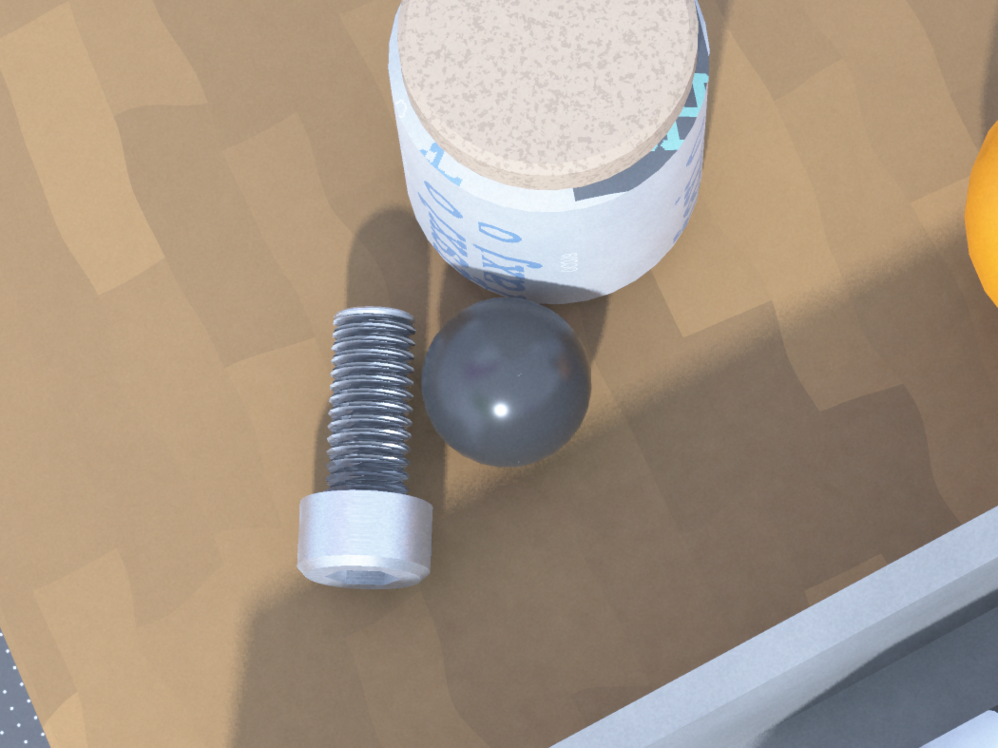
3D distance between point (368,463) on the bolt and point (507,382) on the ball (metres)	0.039
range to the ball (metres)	0.954
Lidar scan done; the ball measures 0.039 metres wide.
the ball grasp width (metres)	0.039
